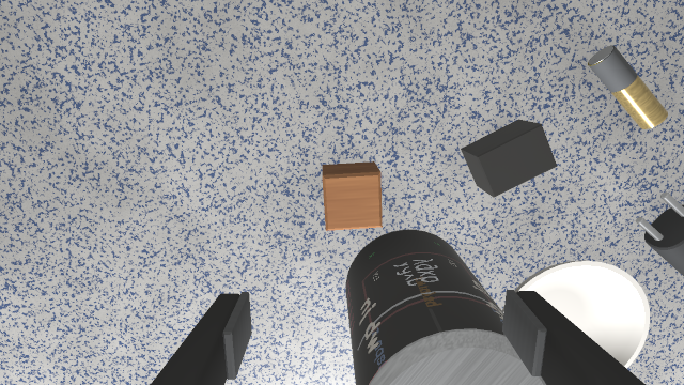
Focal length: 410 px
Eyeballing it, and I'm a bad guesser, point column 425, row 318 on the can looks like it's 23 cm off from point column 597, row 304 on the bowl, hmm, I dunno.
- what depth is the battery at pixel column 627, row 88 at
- Roughly 21.7 cm from the viewpoint.
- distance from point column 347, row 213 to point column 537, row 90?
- Close to 12.7 cm.
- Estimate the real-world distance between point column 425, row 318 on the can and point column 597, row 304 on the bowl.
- The distance is about 17 cm.
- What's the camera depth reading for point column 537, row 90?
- Close to 22.8 cm.
